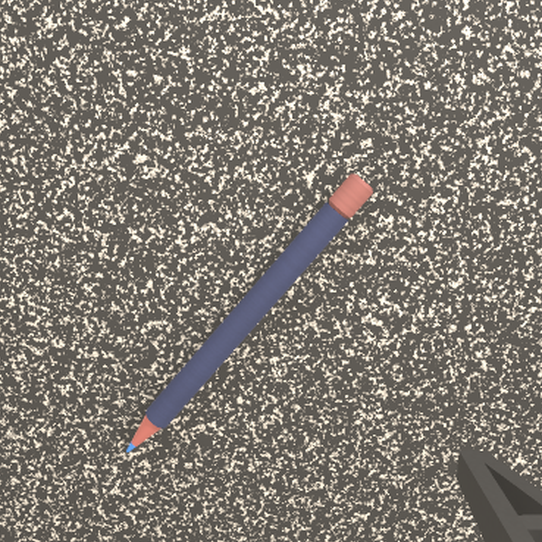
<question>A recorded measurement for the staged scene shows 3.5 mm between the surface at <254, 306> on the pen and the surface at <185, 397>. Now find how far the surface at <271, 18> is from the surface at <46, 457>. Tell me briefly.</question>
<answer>Around 15 cm, point to point.</answer>
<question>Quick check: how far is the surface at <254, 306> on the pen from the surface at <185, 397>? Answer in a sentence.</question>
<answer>About 3.5 cm, going by the photo. Is 3.5 mm a typo?</answer>
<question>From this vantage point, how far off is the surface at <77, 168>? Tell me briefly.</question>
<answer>Looks like 16.6 cm.</answer>
